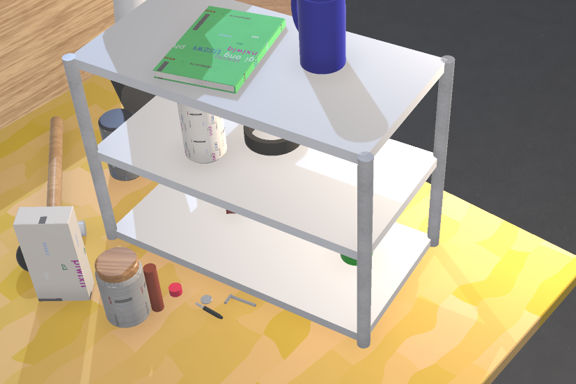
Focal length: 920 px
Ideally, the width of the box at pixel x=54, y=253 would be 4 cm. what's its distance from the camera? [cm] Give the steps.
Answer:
Physical size ≈ 9.3 cm
Edge pixels: (25, 261), (84, 245)
Size in the image = √((84 - 25)² + (261 - 245)²) = 61 px
Distance from the camera = focal length × physical size / size in the image = 920 × 9.3 / 61 = 140.3 cm
